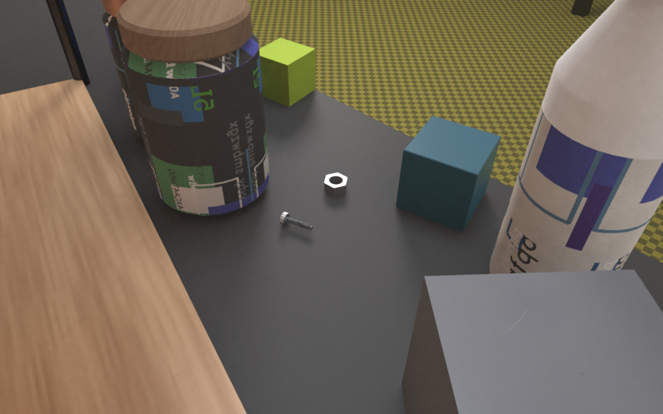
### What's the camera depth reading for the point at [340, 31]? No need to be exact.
225 centimeters

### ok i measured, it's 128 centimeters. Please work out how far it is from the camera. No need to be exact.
128 centimeters

